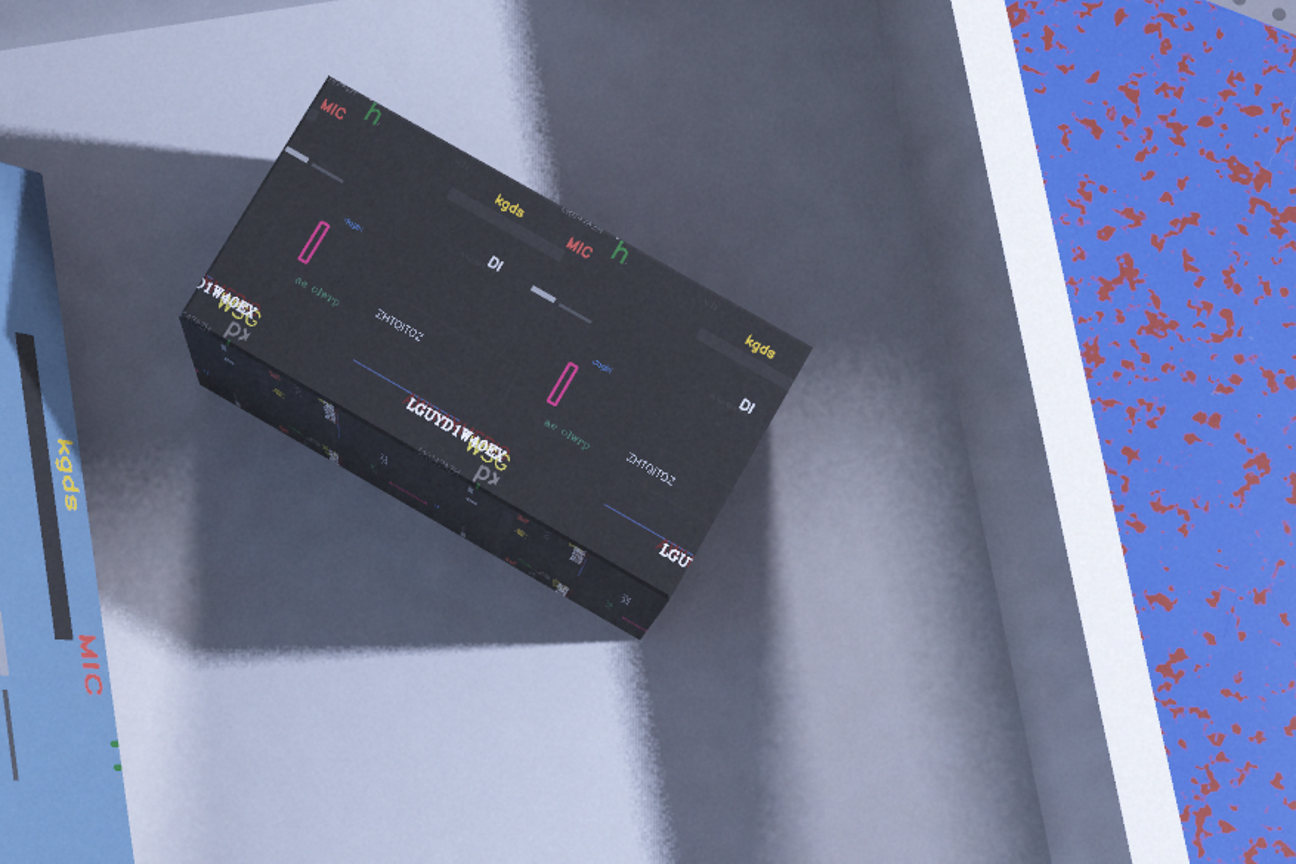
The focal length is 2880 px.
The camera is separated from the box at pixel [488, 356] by 62.6 cm.
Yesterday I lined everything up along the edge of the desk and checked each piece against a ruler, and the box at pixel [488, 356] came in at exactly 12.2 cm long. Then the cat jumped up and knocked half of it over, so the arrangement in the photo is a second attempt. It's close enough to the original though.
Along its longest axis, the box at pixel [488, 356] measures 12.2 cm.
